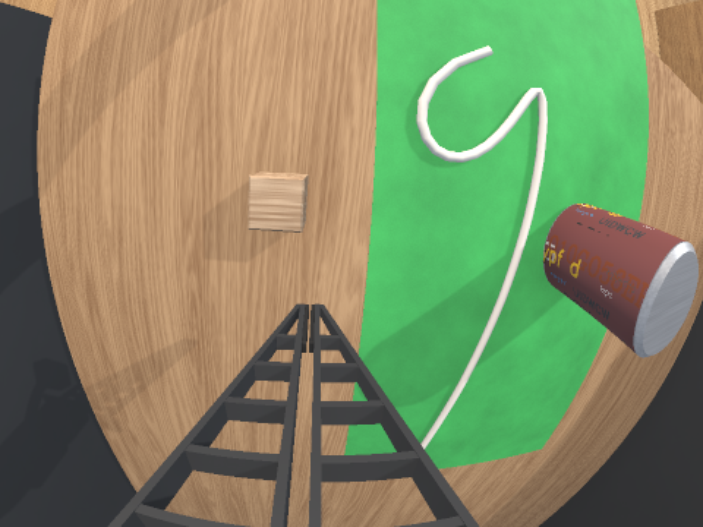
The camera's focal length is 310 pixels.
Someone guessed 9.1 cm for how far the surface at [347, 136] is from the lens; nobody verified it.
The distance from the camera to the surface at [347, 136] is 18.1 cm.
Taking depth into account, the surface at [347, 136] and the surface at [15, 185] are 40.9 cm apart.
